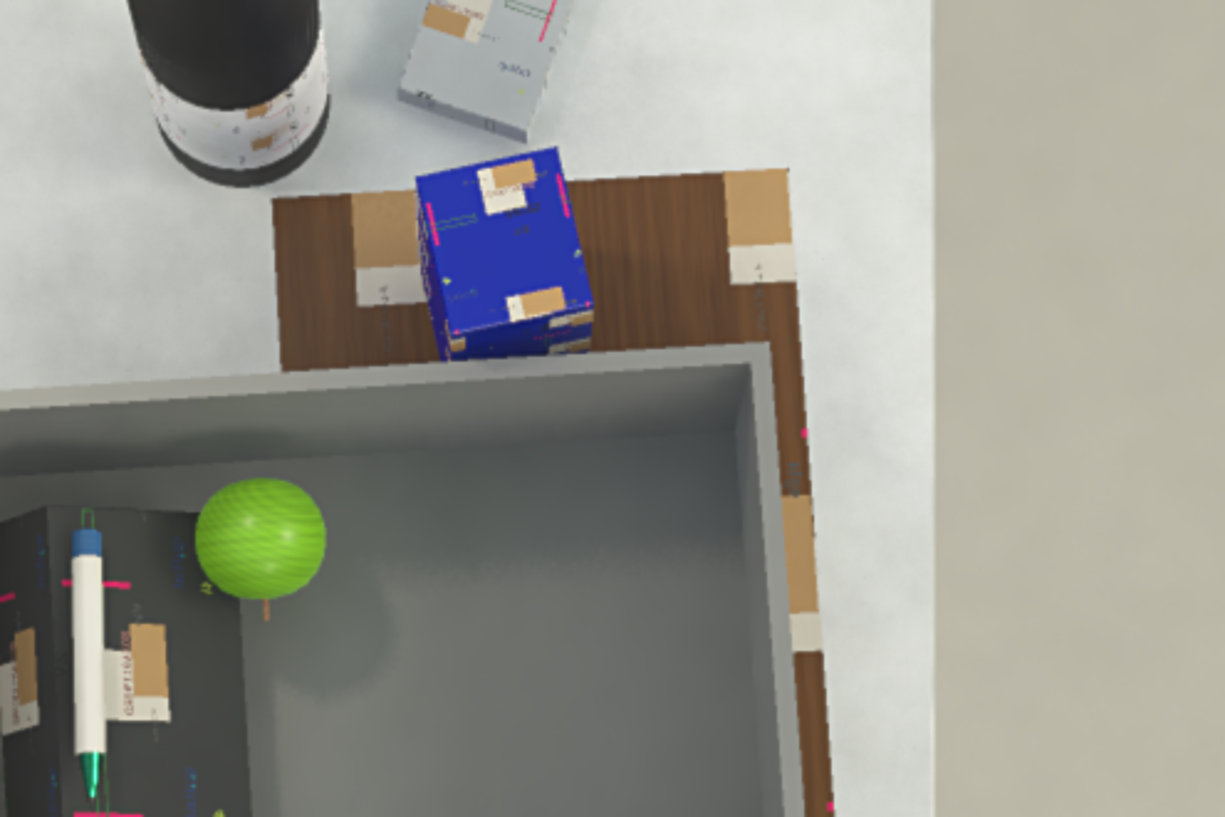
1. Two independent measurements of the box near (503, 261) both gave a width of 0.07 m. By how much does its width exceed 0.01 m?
0.06 m
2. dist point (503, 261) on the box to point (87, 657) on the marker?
0.26 m
